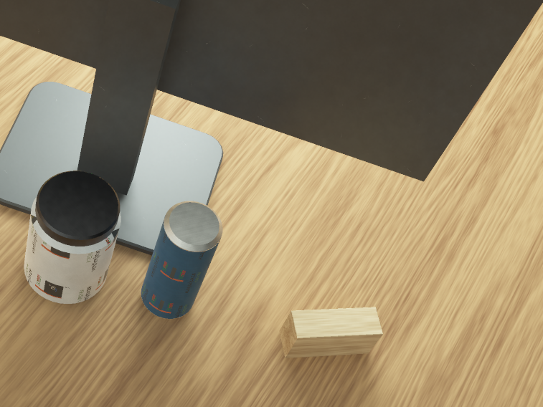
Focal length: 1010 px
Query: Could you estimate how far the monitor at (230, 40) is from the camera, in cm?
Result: about 87.6 centimeters
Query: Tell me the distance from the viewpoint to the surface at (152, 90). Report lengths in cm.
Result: about 90.7 centimeters
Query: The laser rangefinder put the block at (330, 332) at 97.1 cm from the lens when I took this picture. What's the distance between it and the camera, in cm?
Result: 97.1 centimeters
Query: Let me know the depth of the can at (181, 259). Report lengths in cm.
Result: about 88.9 centimeters
